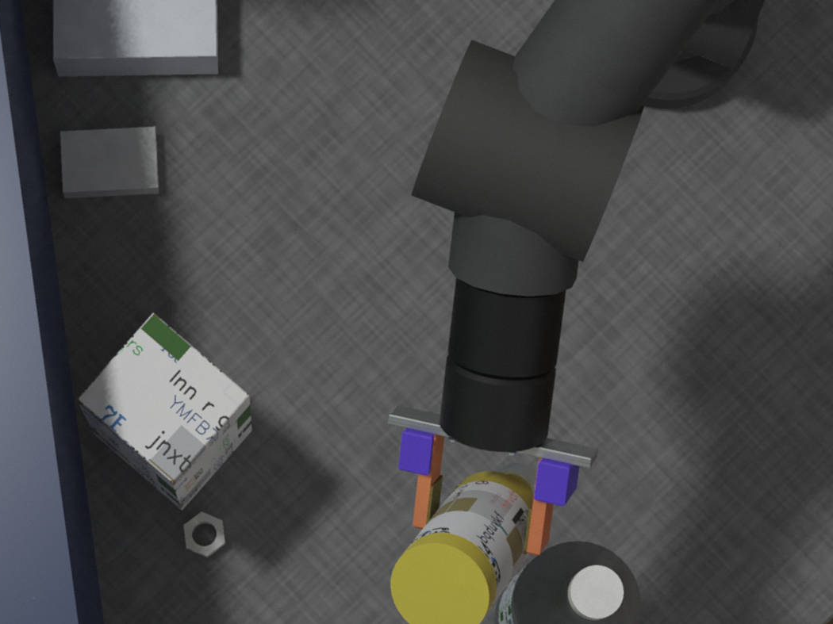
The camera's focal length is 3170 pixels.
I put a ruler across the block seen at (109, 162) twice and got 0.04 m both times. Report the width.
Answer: 0.04 m
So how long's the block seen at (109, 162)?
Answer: 0.06 m
